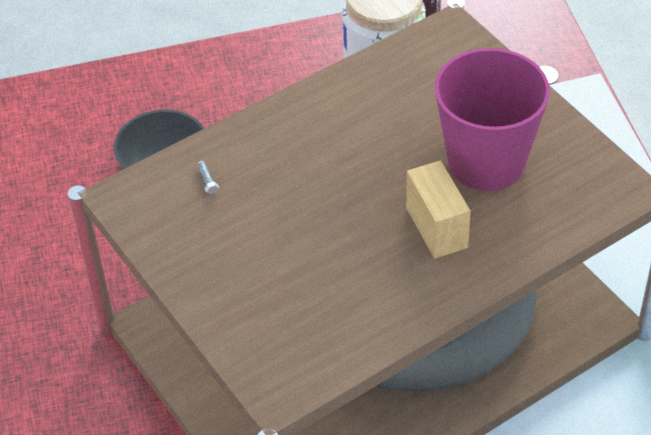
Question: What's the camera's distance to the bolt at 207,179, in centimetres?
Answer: ~118.7 centimeters.

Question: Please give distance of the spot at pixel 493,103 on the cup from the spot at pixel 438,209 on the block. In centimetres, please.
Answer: ~12.5 centimeters.

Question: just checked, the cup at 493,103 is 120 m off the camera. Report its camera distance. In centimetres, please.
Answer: I think there's been a mix-up: it looks like 119.4 centimeters, not 120 m.

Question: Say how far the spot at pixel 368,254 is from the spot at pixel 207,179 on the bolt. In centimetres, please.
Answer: ~14.2 centimeters.

